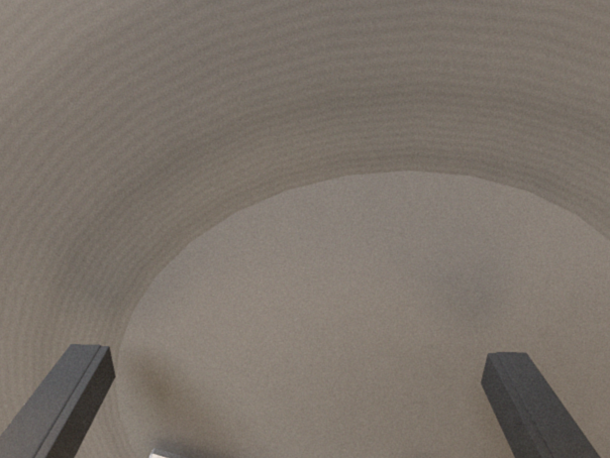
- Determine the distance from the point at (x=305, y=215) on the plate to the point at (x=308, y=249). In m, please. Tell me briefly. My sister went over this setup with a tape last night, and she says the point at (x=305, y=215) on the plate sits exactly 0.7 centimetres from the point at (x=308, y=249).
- Using the given value, 0.007 m.
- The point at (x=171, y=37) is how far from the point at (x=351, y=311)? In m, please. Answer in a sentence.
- It comes to 0.059 m.
